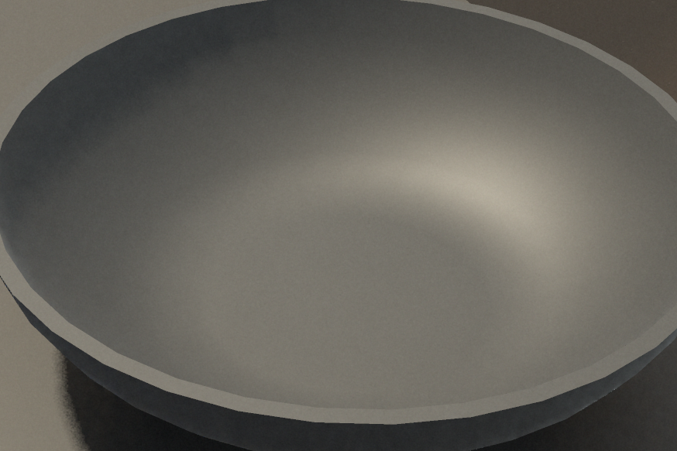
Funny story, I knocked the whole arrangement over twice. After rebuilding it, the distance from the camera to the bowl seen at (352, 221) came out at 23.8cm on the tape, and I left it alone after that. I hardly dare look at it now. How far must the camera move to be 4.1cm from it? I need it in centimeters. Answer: Going by the figure you gave, it's 19.7cm.
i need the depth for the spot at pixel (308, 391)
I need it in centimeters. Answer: 21cm.
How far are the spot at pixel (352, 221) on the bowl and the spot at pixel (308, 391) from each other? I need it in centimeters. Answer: Straight line: 3.5cm.
